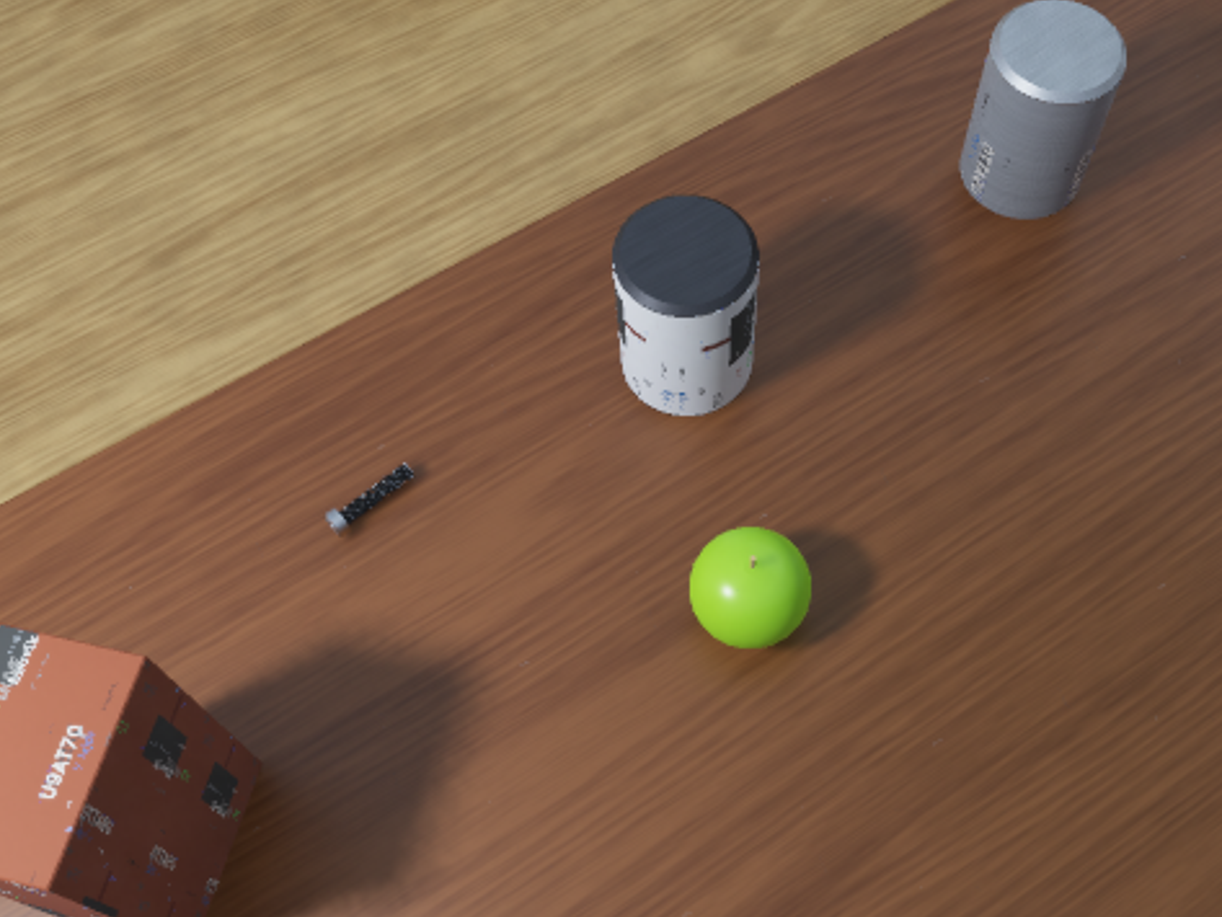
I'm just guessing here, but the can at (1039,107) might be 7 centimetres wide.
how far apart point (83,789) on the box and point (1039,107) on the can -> That's roughly 57 centimetres.
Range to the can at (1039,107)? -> 76.1 centimetres, roughly.
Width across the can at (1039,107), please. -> The can at (1039,107): about 6.9 centimetres.
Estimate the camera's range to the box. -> 53.4 centimetres.
